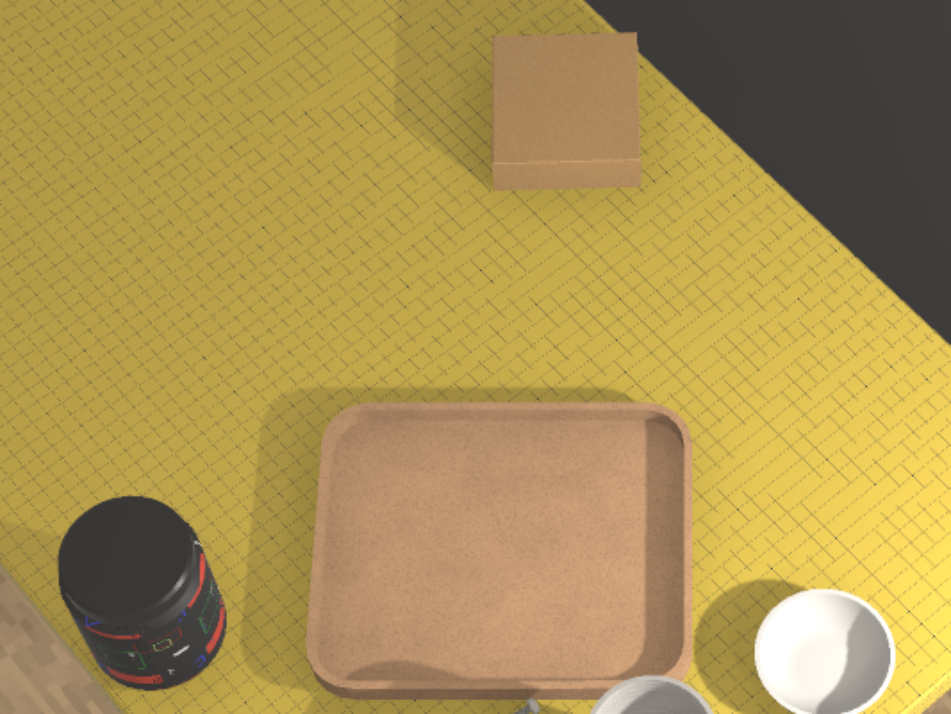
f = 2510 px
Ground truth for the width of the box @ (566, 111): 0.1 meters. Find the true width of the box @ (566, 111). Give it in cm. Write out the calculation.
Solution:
Actual size = 10.0 cm (given)
No estimate is needed, so the answer is 10.0 cm.
